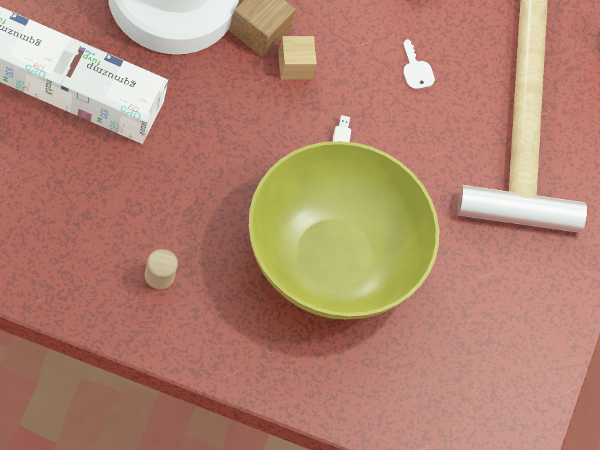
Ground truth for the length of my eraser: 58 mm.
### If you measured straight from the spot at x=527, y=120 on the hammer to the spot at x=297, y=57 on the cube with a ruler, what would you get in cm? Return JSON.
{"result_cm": 21}

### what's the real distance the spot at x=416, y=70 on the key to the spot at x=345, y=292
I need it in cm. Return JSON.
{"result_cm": 23}

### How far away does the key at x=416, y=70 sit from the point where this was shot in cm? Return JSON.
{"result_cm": 243}

